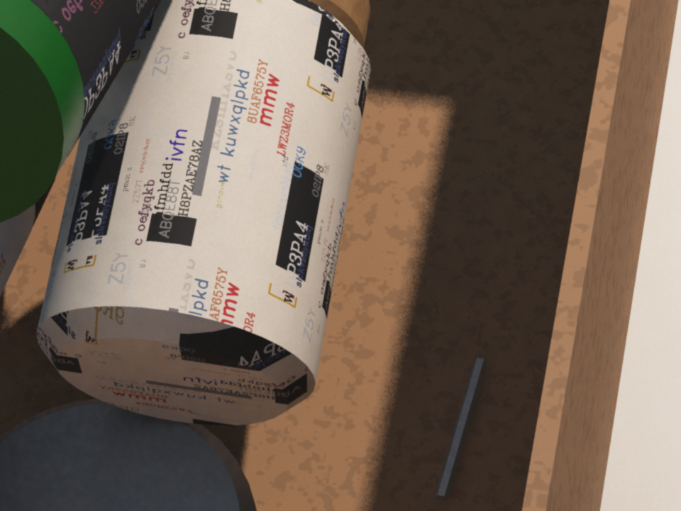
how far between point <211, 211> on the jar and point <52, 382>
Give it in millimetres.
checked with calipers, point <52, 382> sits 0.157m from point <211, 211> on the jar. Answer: 157
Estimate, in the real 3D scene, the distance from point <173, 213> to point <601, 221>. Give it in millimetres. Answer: 150
